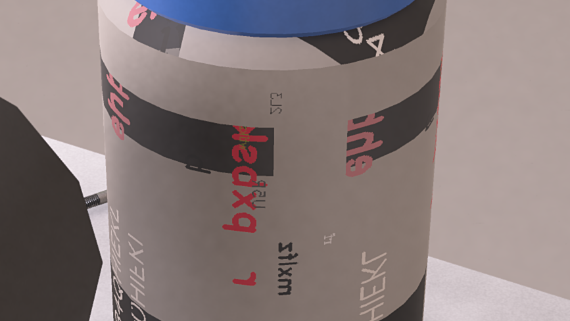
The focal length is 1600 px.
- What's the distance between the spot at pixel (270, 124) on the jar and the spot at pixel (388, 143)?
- about 30 millimeters
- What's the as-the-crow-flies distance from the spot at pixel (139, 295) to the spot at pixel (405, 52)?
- about 92 millimeters
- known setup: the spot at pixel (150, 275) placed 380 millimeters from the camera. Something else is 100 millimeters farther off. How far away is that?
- 480 millimeters
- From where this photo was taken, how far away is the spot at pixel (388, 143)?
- about 359 millimeters
